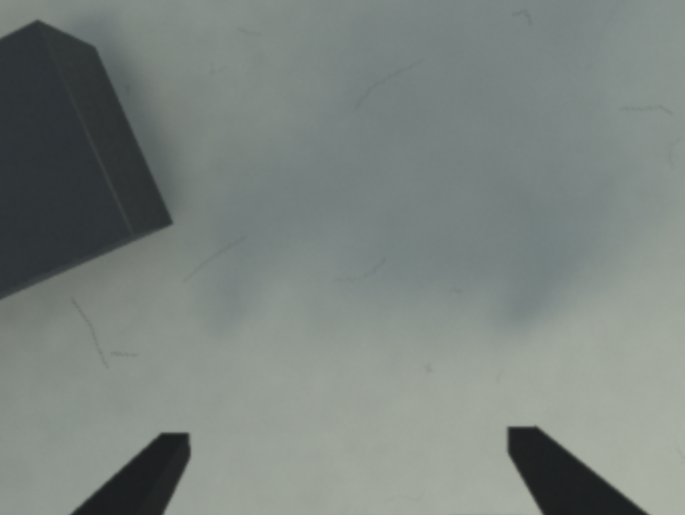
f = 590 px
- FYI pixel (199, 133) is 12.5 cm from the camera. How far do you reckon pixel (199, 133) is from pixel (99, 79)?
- I get 2.3 cm.
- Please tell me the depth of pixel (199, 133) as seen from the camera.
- It's 12.5 cm away.
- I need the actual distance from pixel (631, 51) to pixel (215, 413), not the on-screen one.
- 11.6 cm
